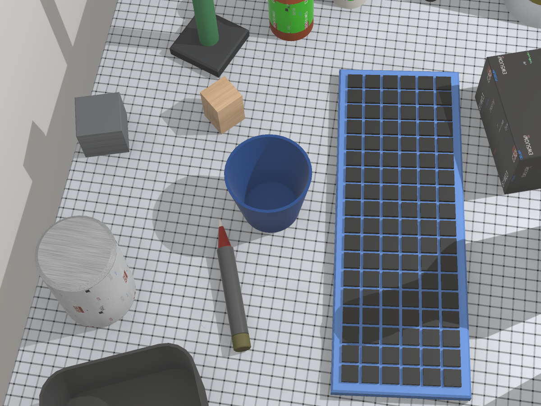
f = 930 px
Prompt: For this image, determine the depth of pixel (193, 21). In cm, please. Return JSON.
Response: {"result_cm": 105.2}

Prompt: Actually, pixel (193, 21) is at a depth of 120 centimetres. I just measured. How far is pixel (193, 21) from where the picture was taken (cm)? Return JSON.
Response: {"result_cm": 120}

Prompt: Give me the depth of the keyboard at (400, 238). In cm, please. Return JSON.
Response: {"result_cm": 106}

